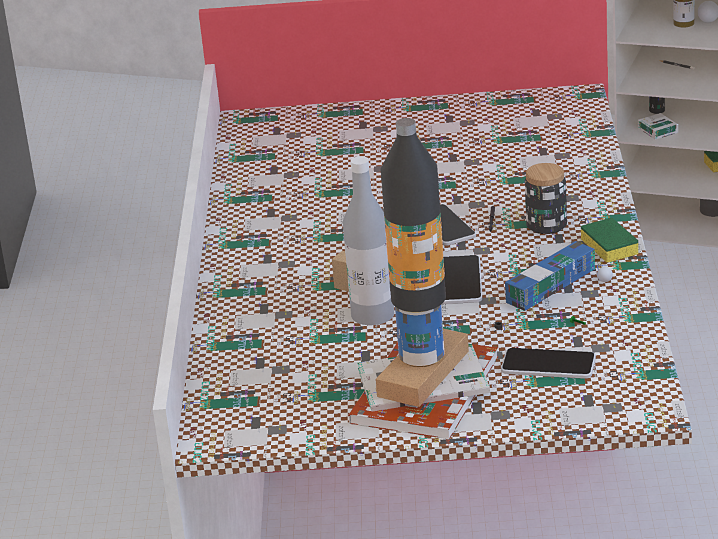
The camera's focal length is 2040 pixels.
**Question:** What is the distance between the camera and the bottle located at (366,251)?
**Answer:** Roughly 11.4 feet from the viewpoint.

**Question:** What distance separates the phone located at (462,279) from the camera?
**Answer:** Its depth is about 11.9 feet.

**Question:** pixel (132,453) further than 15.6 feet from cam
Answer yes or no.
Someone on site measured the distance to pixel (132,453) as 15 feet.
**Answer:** no

